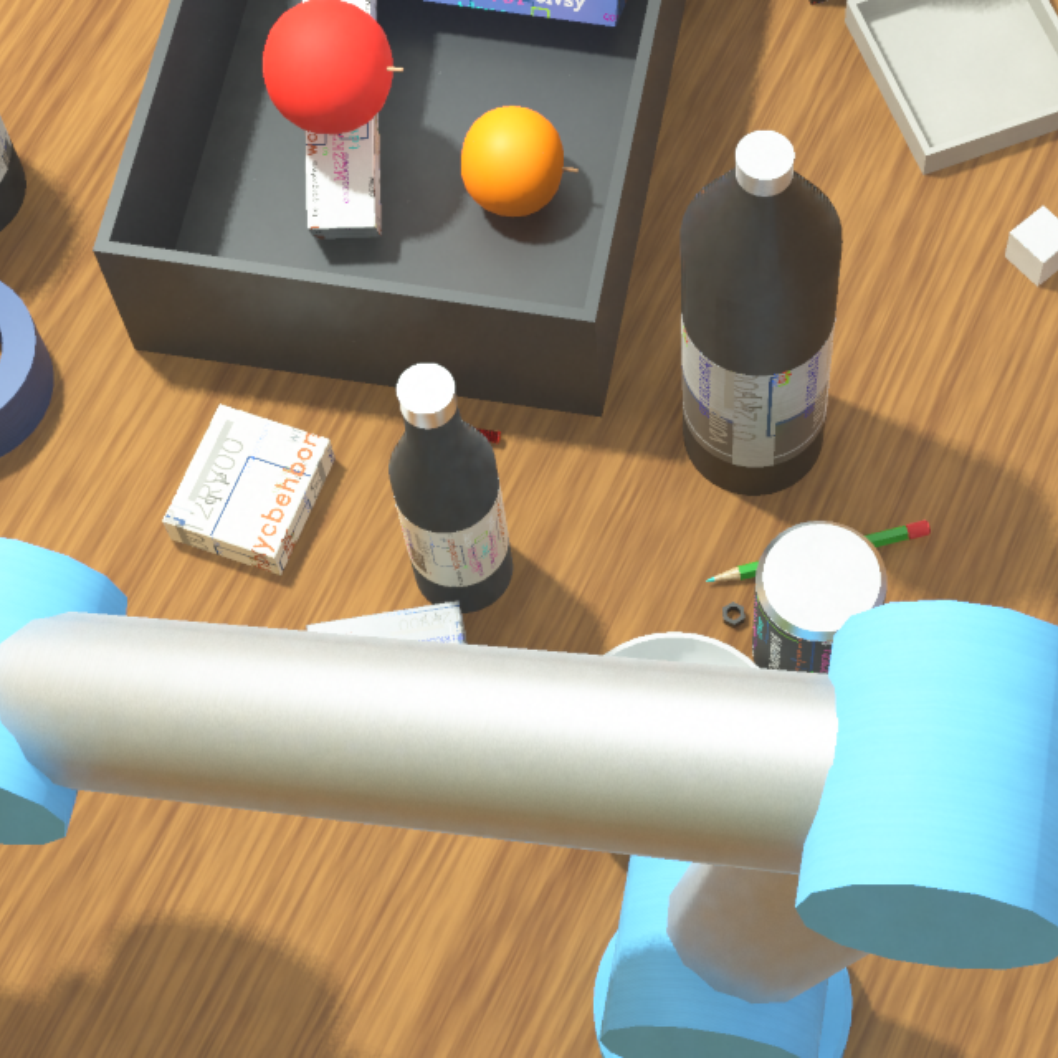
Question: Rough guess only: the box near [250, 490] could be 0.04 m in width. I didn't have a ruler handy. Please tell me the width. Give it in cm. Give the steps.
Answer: Depth ≈ 150.6 cm
Opposite edges: (192, 462), (305, 515)
Size in pixels = √((305 - 192)² + (515 - 462)²) = 125 px
Focal length ≈ 2490 px
Actual size = depth × size in pixels / focal length = 150.6 × 125 / 2490 = 7.6 cm
